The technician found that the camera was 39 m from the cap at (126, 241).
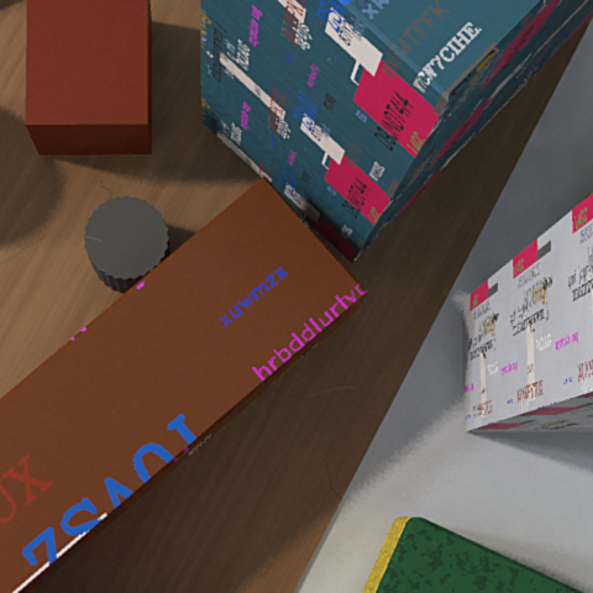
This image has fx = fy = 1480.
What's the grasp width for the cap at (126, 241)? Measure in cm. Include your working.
39 m can't be right, so I'll go by the picture.
Distance from the camera: about 39.0 cm
Endpoints: (93, 265), (157, 211)
Apparent span = sqrt((157 - 93)^2 + (265 - 211)^2) = 84 px
Real span = distance from the camera * apparent span / focal length = 39.0 * 84 / 1480 = 2.2 cm
